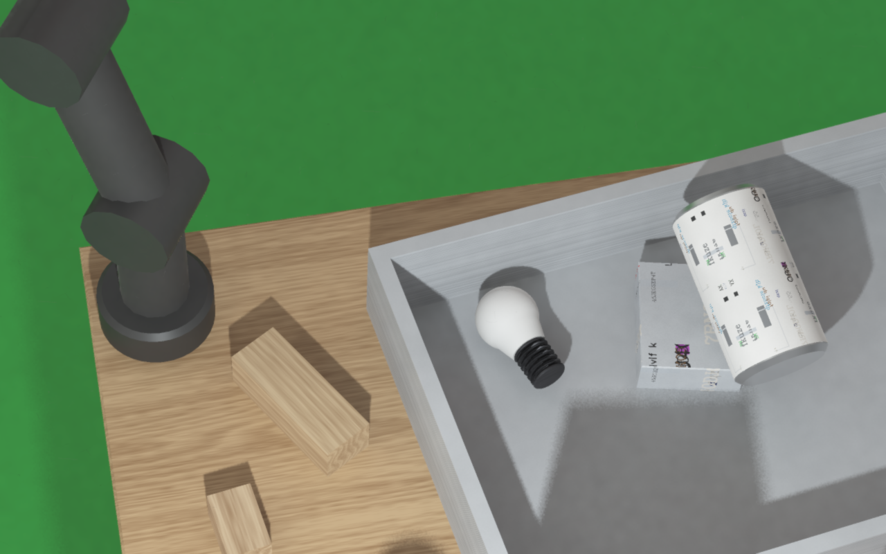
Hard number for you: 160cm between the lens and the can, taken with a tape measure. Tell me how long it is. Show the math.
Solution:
Distance ≈ 160.0 cm (as stated)
Edge pixels: (711, 193), (786, 375)
Apparent span = √((786 − 711)² + (375 − 193)²) = 197 px
Focal length ≈ 2350 px
Real span = distance × apparent span ÷ focal length = 160.0 × 197 ÷ 2350 = 13.4 cm
